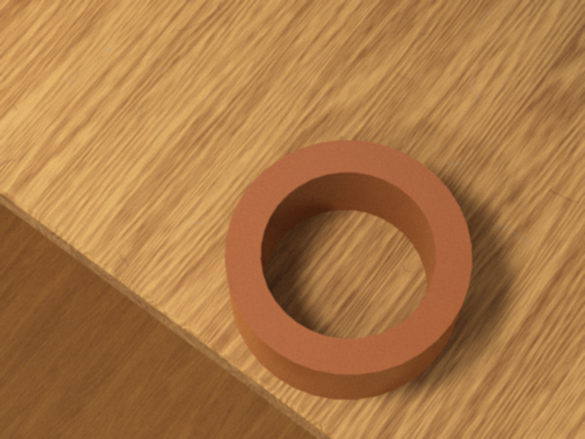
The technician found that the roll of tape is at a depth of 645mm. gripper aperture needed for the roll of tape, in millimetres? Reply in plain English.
106 mm wide.
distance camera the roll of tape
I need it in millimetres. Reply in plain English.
That's 645 mm.
